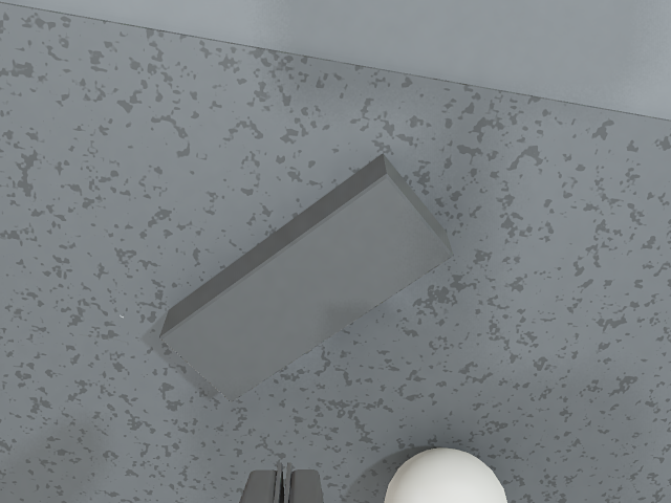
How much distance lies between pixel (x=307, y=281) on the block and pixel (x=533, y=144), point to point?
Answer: Around 71 mm.
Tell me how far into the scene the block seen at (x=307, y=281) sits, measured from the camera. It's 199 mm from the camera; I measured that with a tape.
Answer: 199 mm from the camera.
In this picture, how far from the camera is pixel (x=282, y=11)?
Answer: That's 182 mm.
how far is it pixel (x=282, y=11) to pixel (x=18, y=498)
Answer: Straight line: 192 mm.
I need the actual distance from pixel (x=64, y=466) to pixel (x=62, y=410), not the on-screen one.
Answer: I get 25 mm.
